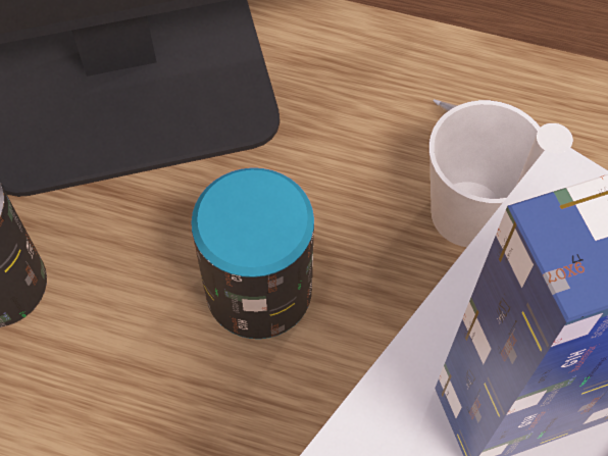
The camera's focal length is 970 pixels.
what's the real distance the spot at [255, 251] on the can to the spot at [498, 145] 20.7 centimetres
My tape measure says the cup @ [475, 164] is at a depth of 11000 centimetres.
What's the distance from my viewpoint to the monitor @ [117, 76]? 75.2 centimetres
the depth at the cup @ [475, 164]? I think there's been a mix-up: it looks like 70 centimetres, not 11000 centimetres.
